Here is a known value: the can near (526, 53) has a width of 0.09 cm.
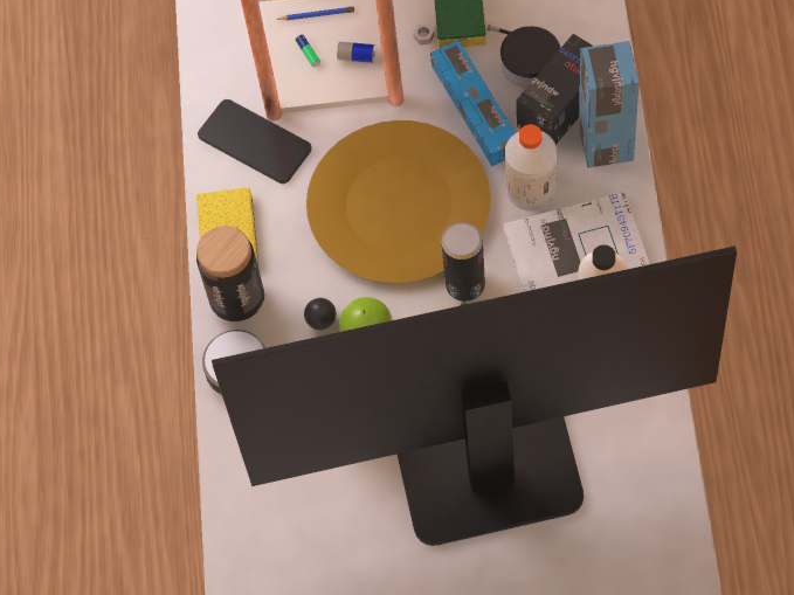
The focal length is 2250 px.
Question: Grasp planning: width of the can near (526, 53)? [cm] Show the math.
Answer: 0.09 cm can't be right, so I'll go by the picture.
Distance from the camera ≈ 314.5 cm
Edge pixels: (505, 75), (544, 29)
Size in pixels = sqrt((544 - 505)^2 + (75 - 29)^2) = 60 px
Physical size = distance from the camera * size in pixels / focal length = 314.5 * 60 / 2250 = 8.4 cm
